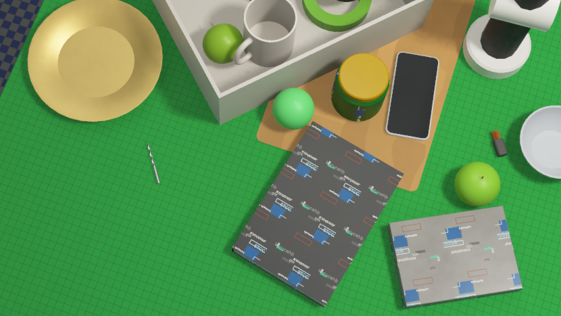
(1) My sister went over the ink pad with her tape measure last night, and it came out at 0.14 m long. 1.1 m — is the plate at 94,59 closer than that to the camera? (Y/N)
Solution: N.
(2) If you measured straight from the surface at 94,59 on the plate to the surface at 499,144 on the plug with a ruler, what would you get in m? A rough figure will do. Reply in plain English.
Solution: Roughly 0.7 m in a straight line.
